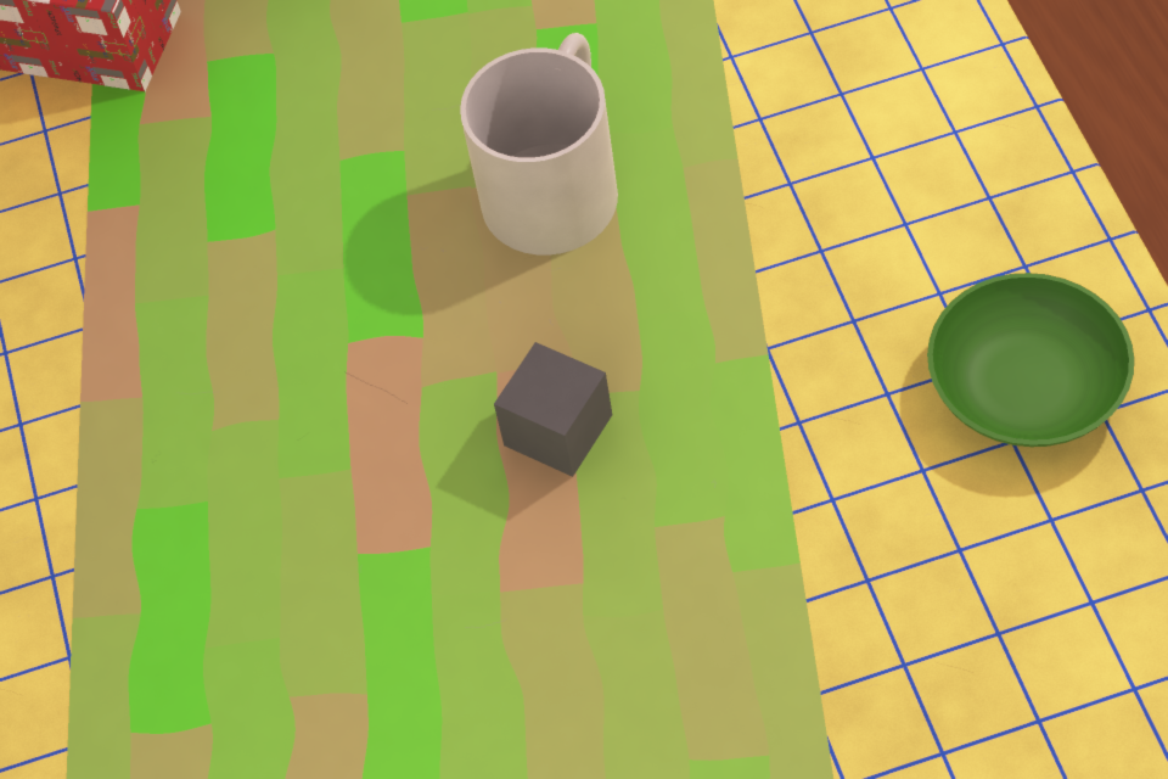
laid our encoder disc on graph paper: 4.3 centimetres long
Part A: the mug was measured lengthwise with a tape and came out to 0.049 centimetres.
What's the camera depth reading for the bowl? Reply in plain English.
It's about 128 centimetres away.
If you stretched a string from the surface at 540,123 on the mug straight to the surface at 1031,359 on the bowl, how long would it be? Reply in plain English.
About 32 centimetres apart.
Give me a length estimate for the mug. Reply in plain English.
It looks closer to 12 centimetres, so I'd double-check that 0.049 centimetres.
